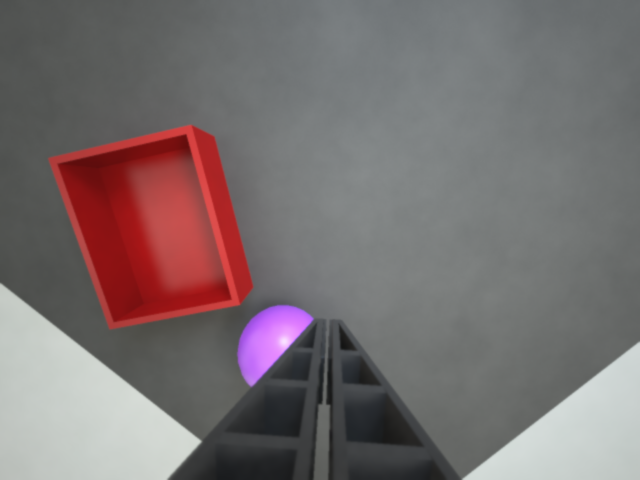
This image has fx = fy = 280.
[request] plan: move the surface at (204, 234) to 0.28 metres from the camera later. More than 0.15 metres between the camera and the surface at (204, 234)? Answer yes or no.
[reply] yes
